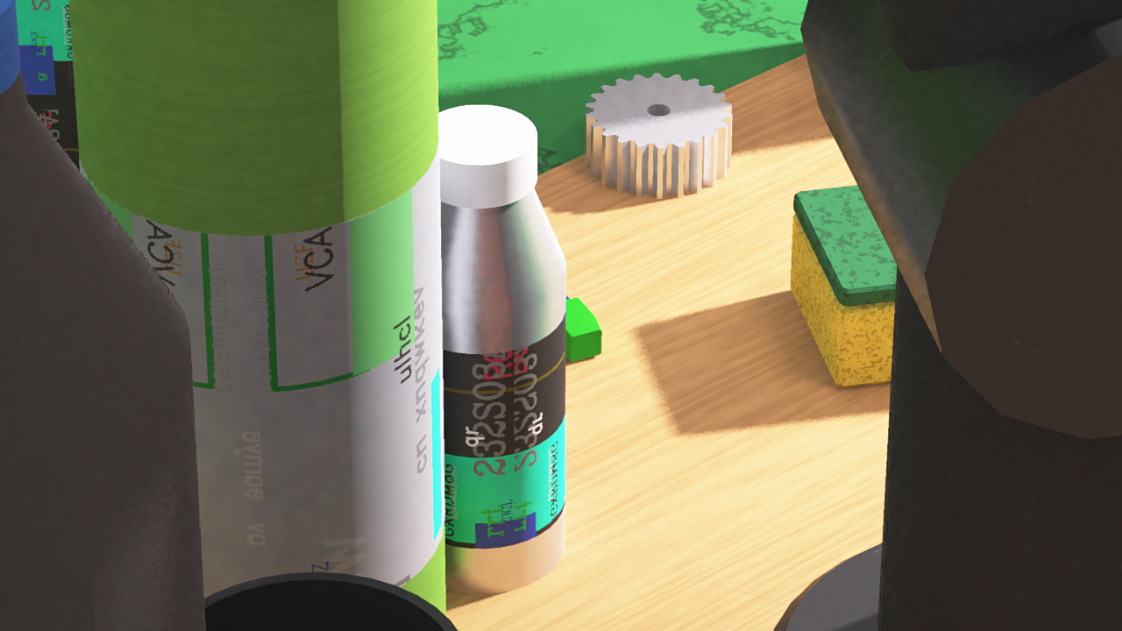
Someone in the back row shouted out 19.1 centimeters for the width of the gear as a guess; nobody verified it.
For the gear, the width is 4.5 centimeters.
